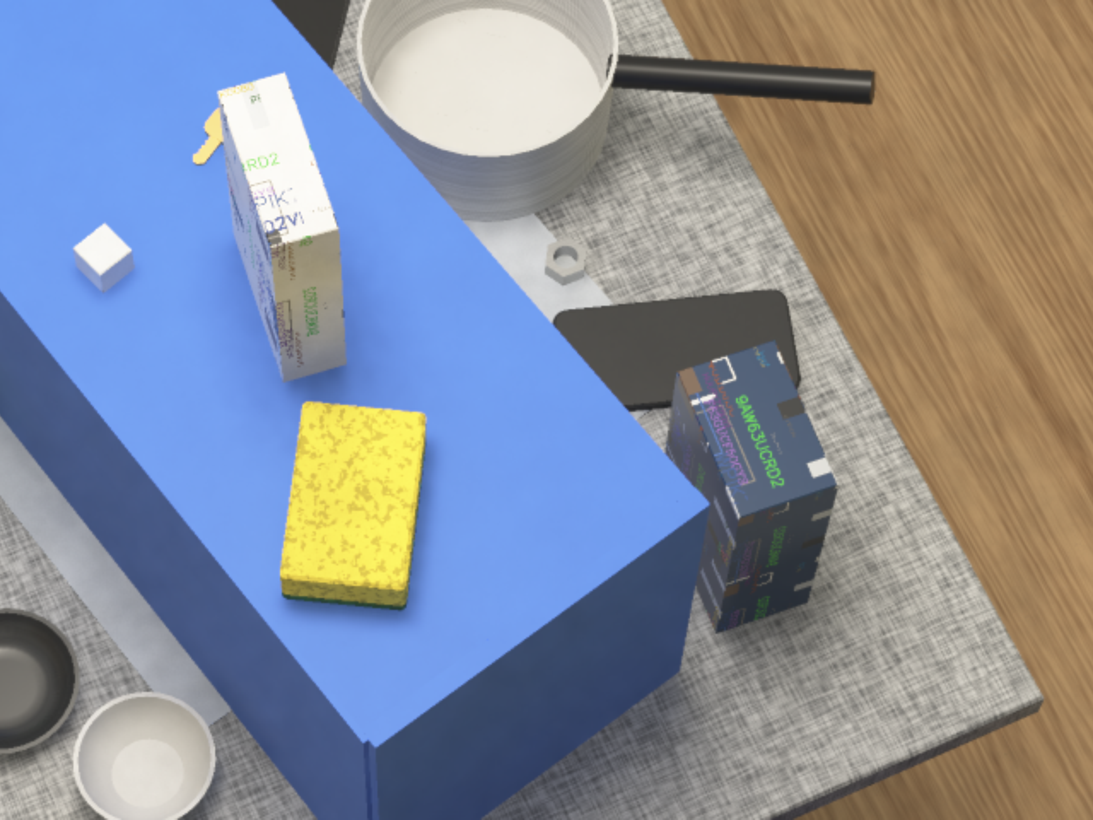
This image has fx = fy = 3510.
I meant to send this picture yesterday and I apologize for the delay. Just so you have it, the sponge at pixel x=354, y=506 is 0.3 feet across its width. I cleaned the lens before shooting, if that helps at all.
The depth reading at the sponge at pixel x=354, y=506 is 8.2 feet.
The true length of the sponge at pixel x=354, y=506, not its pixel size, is 0.5 feet.
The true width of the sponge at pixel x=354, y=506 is 0.3 feet.
